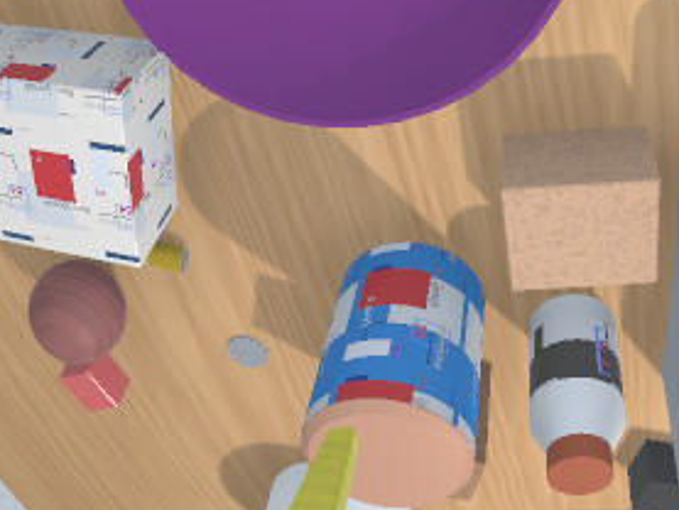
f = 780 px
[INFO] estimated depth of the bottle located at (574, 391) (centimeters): 33
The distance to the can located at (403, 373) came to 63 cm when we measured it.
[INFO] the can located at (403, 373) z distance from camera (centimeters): 63
